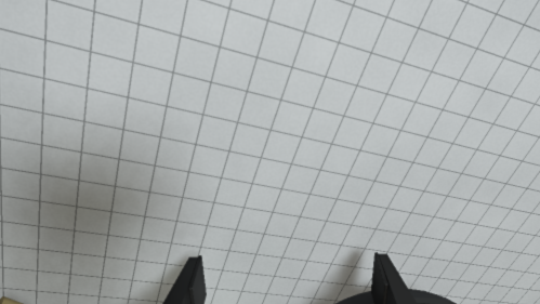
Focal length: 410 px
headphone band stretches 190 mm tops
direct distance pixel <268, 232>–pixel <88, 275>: 67 mm.
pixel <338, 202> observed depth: 147 mm.
